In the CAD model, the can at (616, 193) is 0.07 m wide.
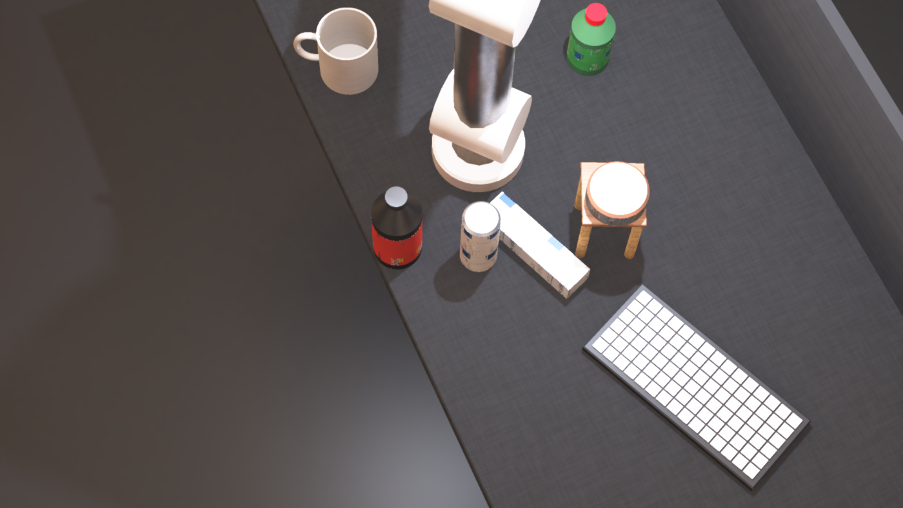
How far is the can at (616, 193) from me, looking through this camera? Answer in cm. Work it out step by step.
Real size = 7.0 cm (your figure)
Opposite edges: (587, 186), (647, 201)
Size in pixels = sqrt((647 - 587)^2 + (201 - 186)^2) = 62 px
Focal length ≈ 1660 px
Distance = focal length * real size / size in pixels = 1660 * 7.0 / 62 = 187.4 cm
